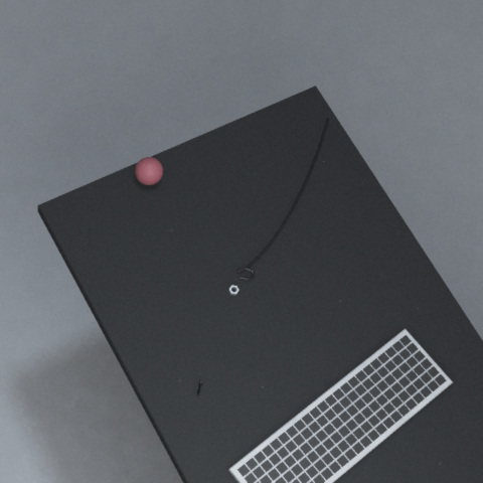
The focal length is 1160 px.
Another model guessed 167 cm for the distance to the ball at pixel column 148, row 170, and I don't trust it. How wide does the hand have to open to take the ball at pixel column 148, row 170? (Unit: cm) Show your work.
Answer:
Distance from the camera ≈ 221.1 cm
Endpoints: (139, 161), (158, 180)
Apparent span = √((158 - 139)² + (180 - 161)²) = 27 px
Actual span = distance from the camera × apparent span / focal length = 221.1 × 27 / 1160 = 5.1 cm
